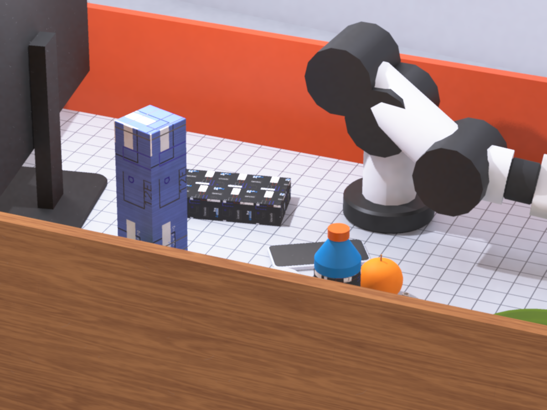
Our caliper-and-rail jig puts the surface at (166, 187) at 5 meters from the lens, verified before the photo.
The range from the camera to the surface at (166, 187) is 5 meters.
